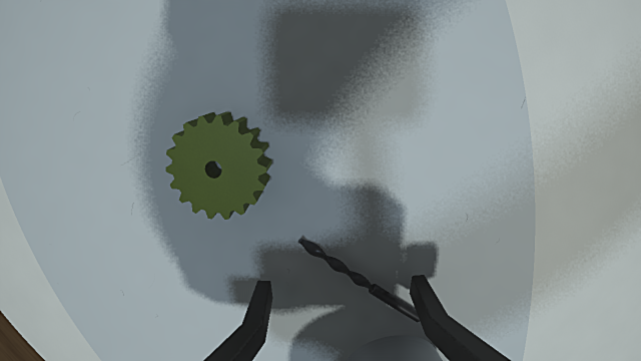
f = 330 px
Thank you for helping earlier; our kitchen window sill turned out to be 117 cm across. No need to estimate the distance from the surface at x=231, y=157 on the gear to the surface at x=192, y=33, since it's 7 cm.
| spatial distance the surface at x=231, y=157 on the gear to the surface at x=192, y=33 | 7 cm. |
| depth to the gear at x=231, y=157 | 15 cm. |
